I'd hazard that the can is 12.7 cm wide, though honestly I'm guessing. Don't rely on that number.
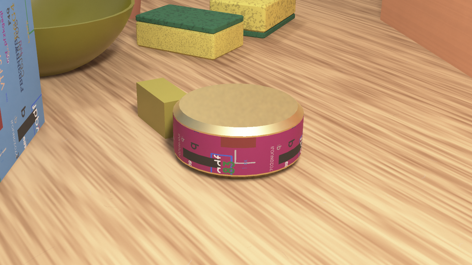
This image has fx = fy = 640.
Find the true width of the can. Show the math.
Distance from the camera ≈ 40.5 cm
Edge pixels: (173, 131), (302, 131)
Apparent size = 302 - 173 = 129 px
Real size = distance from the camera * apparent size / focal length = 40.5 * 129 / 640 = 8.2 cm
